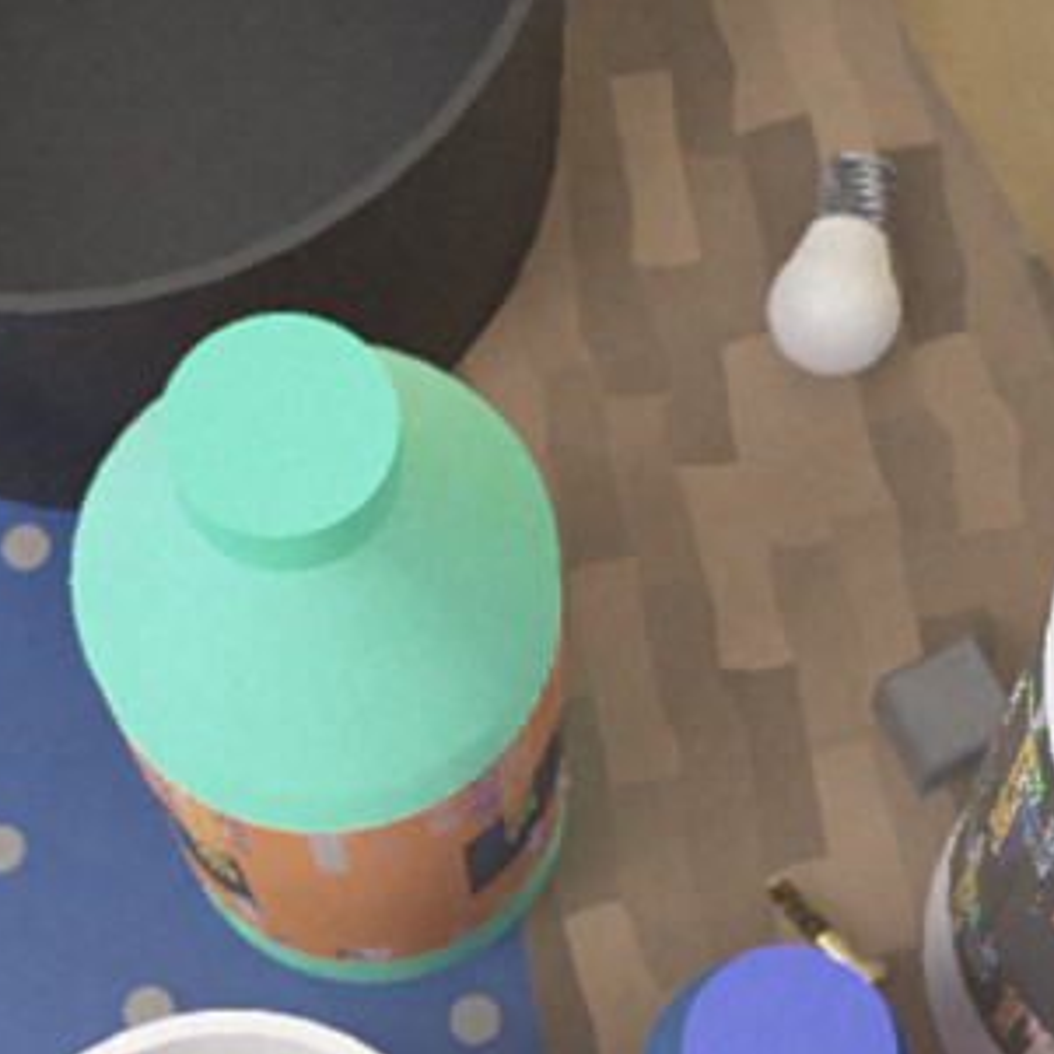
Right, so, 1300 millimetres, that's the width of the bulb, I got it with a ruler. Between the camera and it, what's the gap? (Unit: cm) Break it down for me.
1300 millimetres can't be right, so I'll go by the picture.
Physical size ≈ 1.8 cm
Opposite edges: (789, 262), (887, 262)
Size in the image = 887 - 789 = 98 px
Focal length ≈ 3110 px
Distance from the camera = focal length * physical size / size in the image = 3110 * 1.8 / 98 = 57.1 cm
